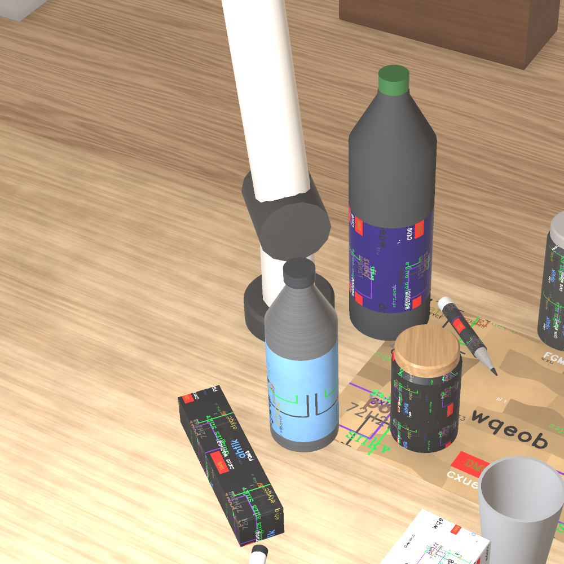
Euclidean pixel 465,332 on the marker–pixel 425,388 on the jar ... 0.19 metres.
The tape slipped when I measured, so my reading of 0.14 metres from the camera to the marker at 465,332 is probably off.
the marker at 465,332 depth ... 1.6 metres.
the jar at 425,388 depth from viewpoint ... 1.43 metres.
